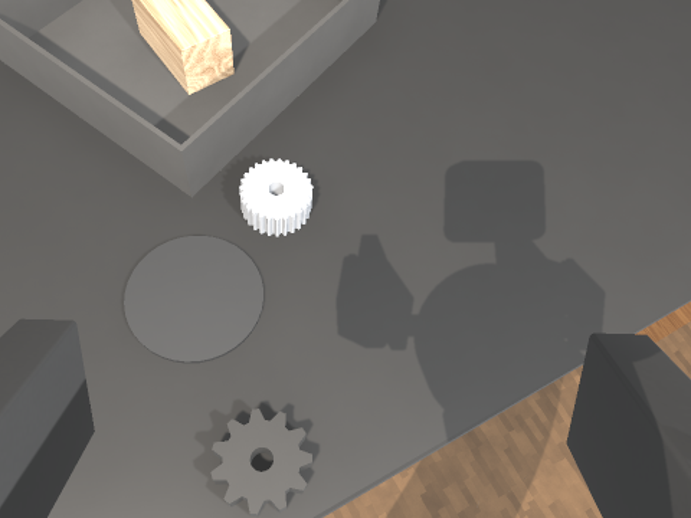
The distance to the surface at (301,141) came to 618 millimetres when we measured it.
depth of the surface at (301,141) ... 618 millimetres.
